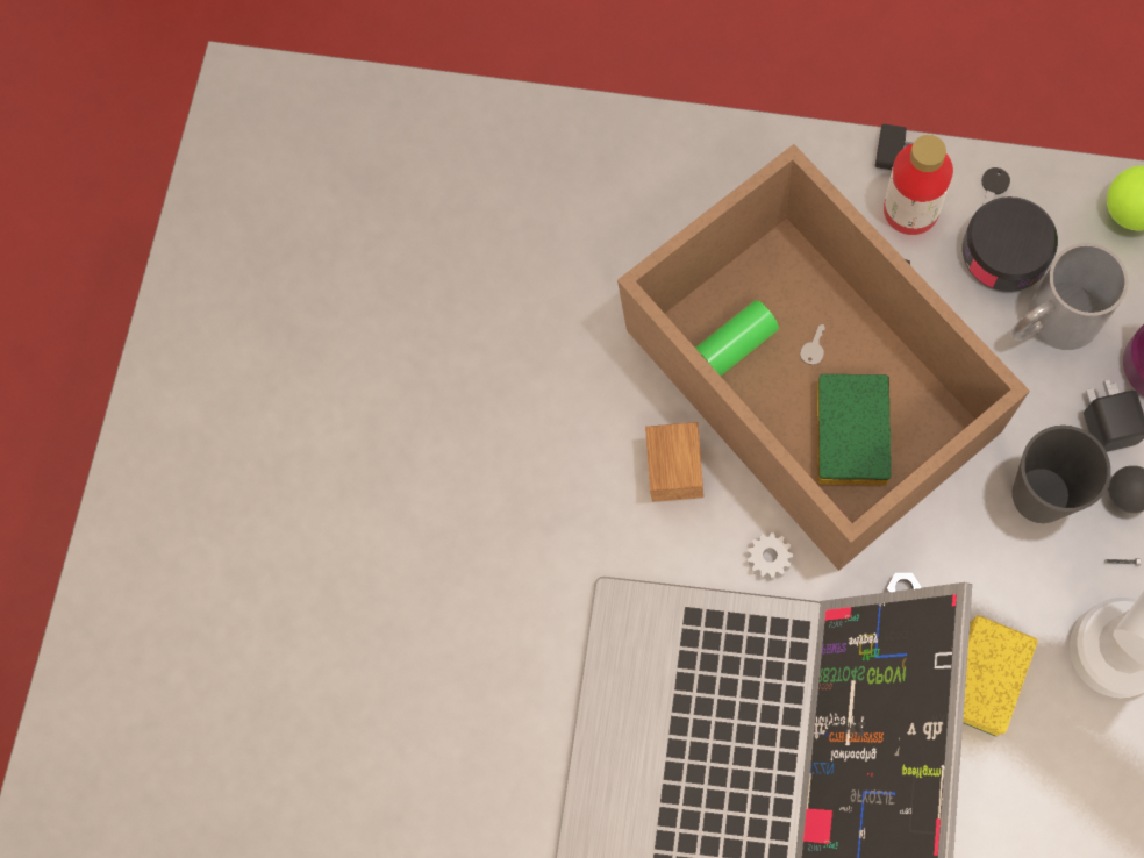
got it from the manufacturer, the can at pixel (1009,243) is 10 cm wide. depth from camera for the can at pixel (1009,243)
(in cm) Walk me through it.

Physical span = 10.0 cm (as stated)
Endpoints: (969, 223), (1050, 264)
Apparent span = sqrt((1050 - 969)^2 + (264 - 223)^2) = 91 px
Focal length: about 1370 px
Depth = focal length * physical span / apparent span = 1370 * 10.0 / 91 = 150.5 cm
